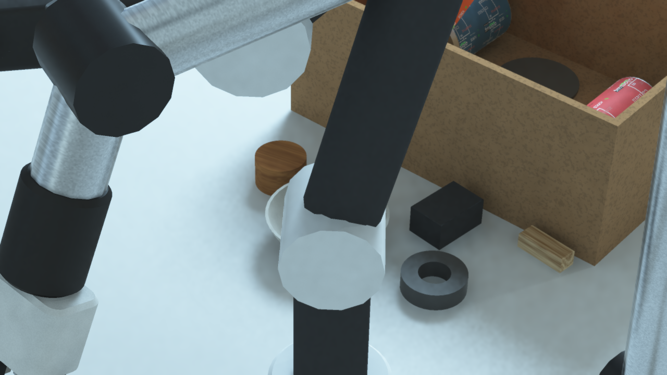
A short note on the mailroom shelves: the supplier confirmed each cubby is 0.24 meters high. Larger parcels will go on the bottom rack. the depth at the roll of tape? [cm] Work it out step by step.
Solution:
Actual size ~ 6.4 cm
Edges: (400, 278), (467, 282)
Size in the image = sqrt((467 - 400)**2 + (282 - 278)**2) = 67 px
Focal length ~ 1490 px
Distance = focal length * actual size / size in the image = 1490 * 6.4 / 67 = 142.3 cm
